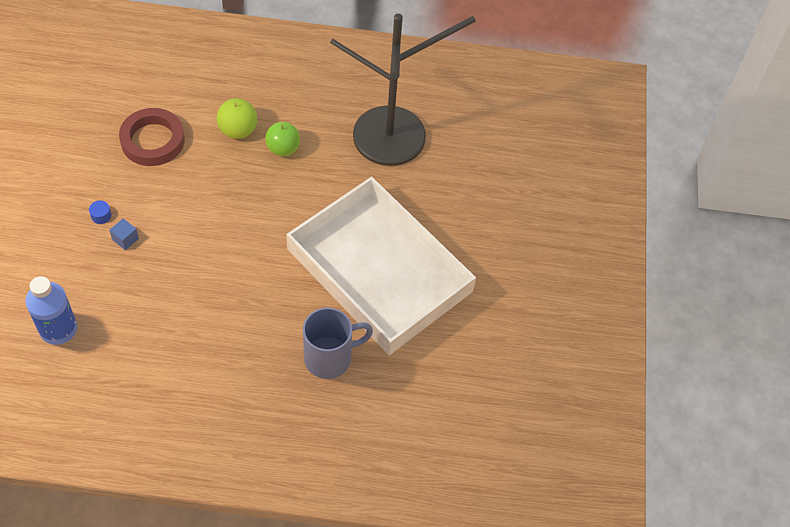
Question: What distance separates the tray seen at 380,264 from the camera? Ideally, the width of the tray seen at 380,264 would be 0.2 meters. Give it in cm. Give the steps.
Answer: Physical size ≈ 27.5 cm
Edge pixels: (327, 206), (435, 319)
Size in the image = √((435 − 327)² + (319 − 206)²) = 156 px
Focal length ≈ 1130 px
Depth = focal length × physical size / size in the image = 1130 × 27.5 / 156 = 199.2 cm
